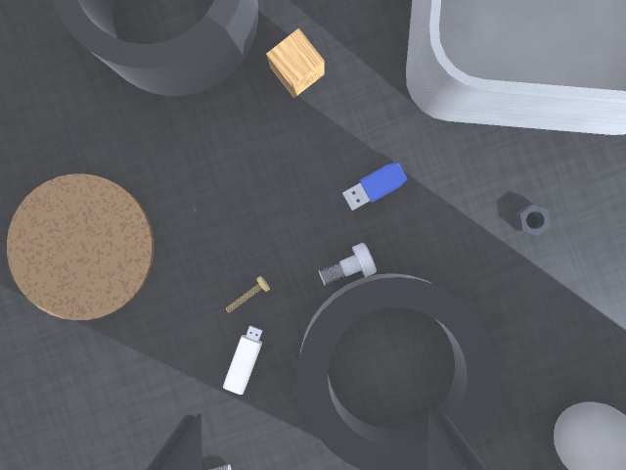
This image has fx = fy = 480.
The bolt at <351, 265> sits 271 mm from the camera.
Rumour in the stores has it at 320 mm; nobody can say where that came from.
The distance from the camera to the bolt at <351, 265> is 271 mm.
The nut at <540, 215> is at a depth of 278 mm.
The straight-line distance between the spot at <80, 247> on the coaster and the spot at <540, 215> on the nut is 272 mm.
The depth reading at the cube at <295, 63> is 263 mm.
